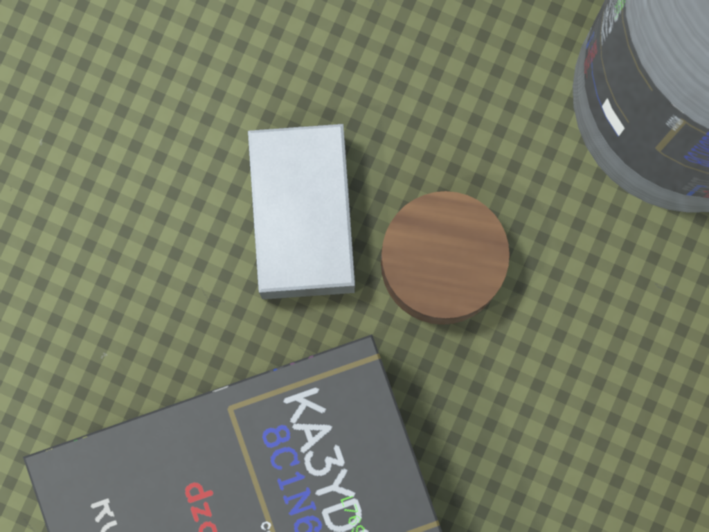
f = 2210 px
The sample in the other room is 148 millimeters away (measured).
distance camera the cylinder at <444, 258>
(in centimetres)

76.9

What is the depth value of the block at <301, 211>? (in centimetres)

77

